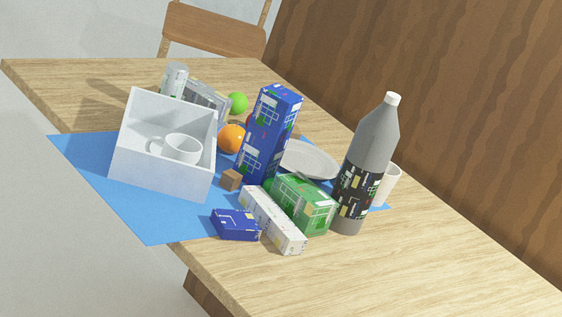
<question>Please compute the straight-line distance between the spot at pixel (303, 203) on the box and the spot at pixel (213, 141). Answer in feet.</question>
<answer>0.8 feet</answer>
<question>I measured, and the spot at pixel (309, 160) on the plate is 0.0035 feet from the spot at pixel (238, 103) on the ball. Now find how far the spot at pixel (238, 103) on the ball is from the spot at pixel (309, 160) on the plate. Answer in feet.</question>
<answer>About 0.8 feet, going by the photo. Is 0.0035 feet a typo?</answer>
